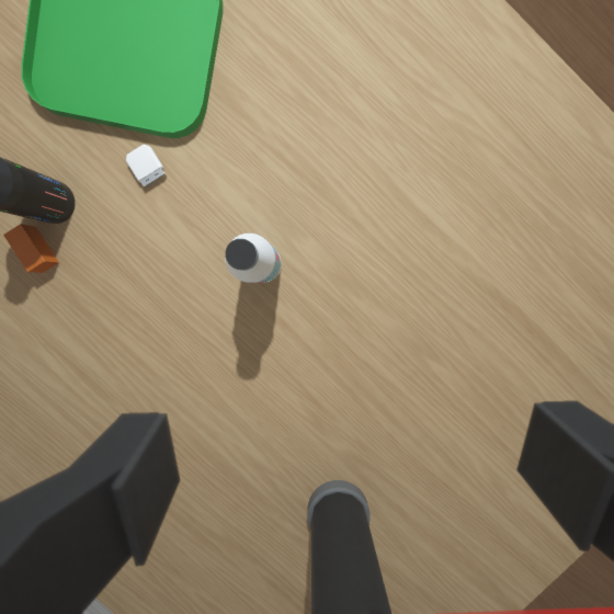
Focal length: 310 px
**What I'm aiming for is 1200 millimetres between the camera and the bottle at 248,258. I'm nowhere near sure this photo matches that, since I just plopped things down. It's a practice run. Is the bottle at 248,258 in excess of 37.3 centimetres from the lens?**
No.

